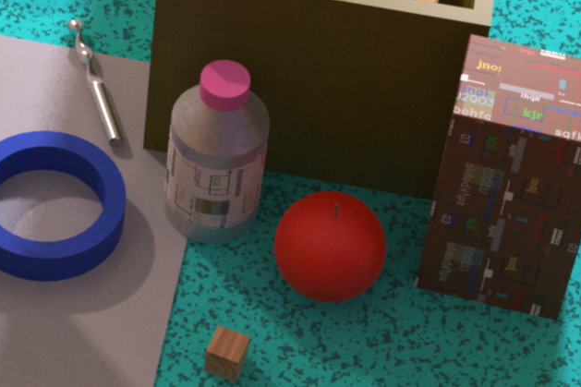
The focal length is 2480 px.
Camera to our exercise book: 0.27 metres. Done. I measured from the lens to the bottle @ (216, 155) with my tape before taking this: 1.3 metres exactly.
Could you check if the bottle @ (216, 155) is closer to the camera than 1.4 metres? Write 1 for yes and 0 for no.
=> 1
